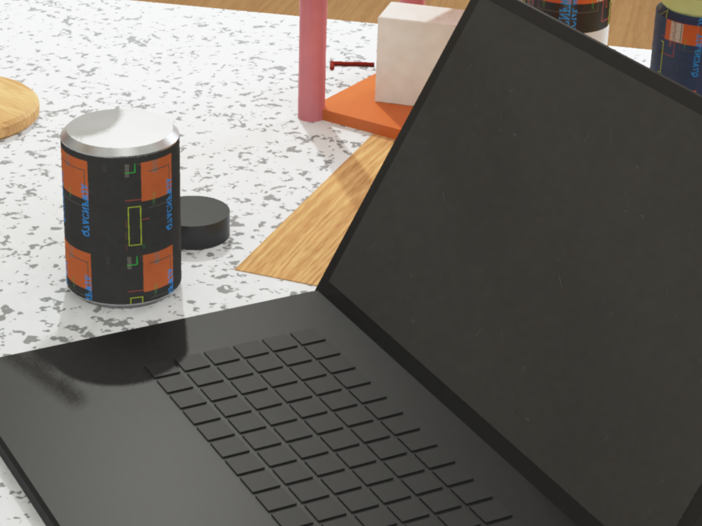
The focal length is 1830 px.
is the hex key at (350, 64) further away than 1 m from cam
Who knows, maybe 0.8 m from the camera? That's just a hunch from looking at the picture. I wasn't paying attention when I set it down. yep
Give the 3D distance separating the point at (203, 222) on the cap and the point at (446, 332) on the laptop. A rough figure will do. 0.25 m
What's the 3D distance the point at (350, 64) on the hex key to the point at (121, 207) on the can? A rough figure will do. 0.49 m
